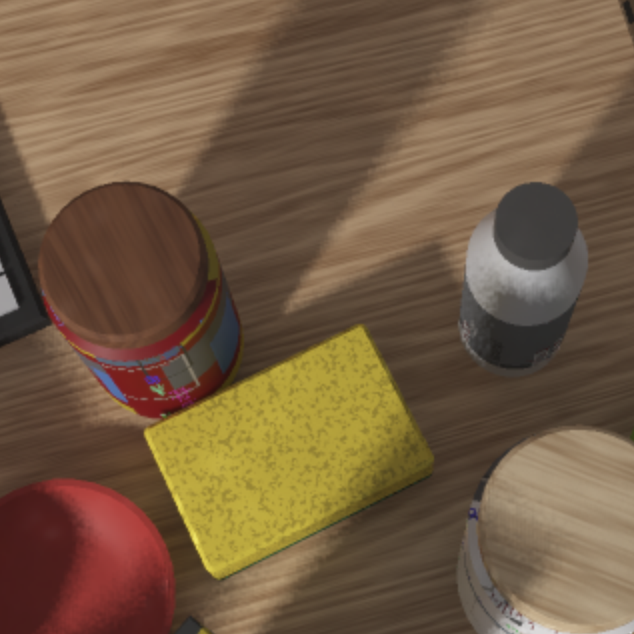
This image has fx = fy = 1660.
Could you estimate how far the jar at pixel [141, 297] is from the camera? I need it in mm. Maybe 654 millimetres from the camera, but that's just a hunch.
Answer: 611
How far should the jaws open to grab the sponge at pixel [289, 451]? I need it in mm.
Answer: 71
